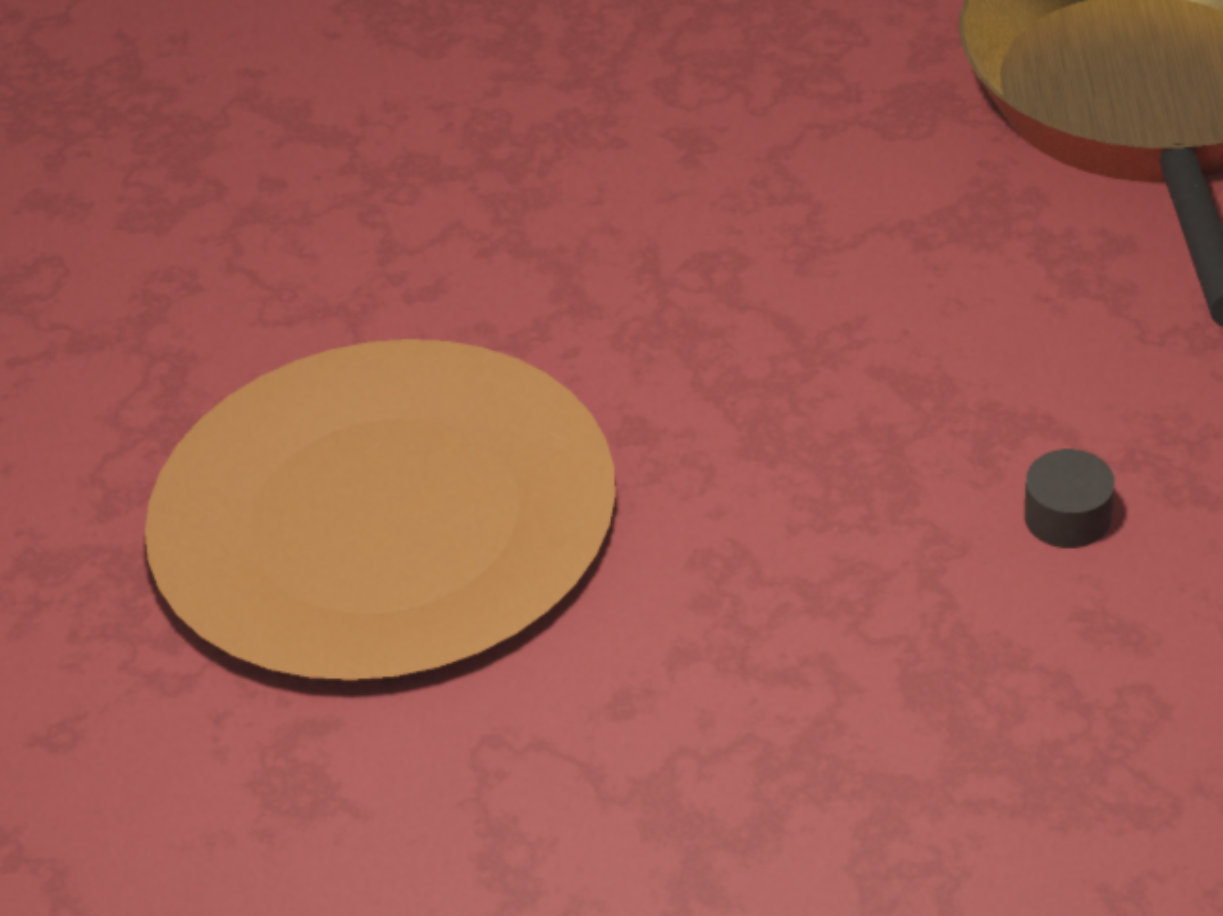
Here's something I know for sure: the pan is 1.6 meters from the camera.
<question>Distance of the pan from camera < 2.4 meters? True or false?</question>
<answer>True</answer>
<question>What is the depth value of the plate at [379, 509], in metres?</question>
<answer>The plate at [379, 509] is at a depth of 1.3 meters.</answer>
